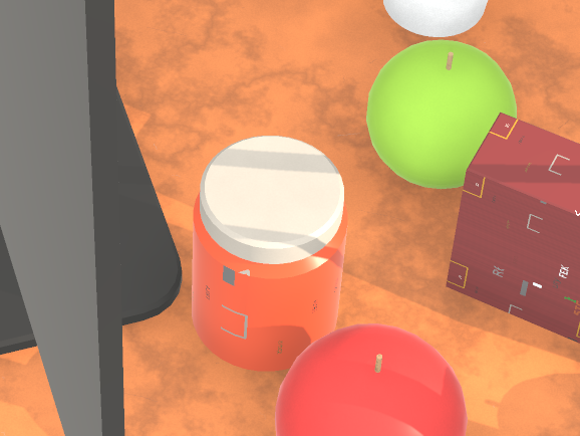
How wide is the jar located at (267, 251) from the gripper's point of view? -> ~2.6 inches
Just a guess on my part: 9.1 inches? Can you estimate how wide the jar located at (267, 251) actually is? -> ~2.6 inches
